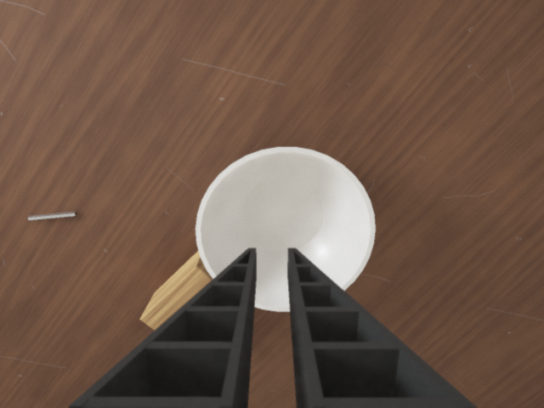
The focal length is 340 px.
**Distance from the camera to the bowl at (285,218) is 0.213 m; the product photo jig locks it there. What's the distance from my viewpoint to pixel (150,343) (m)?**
0.062m

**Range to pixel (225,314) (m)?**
0.075m

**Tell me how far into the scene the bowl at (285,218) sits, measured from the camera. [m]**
0.213m

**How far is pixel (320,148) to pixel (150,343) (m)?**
0.16m

